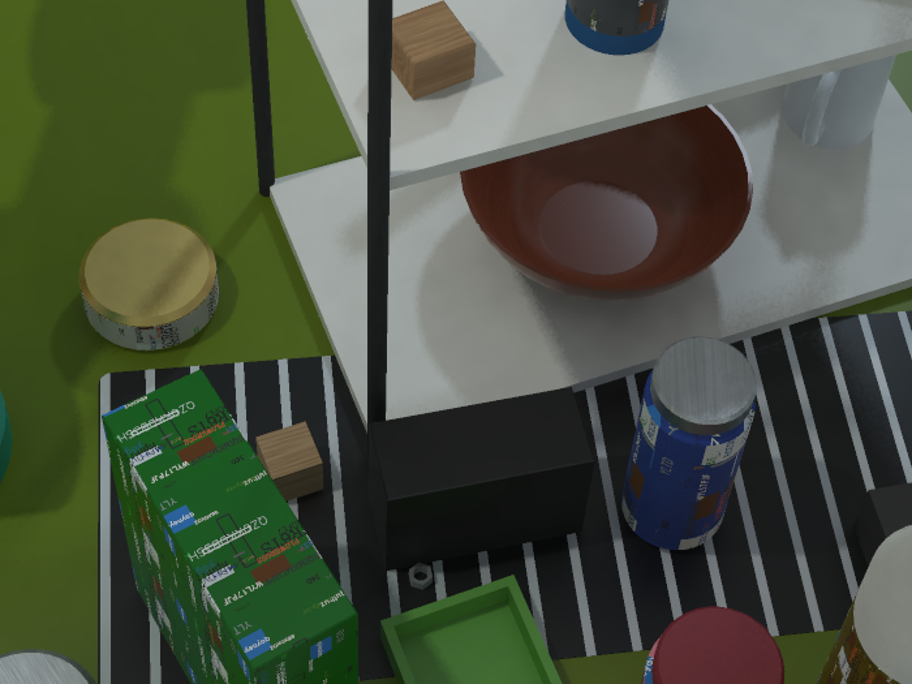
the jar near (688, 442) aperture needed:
0.06 meters
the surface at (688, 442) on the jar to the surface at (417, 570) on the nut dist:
0.192 meters
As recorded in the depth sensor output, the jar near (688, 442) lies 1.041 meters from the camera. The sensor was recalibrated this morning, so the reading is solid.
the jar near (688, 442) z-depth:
1.041 meters
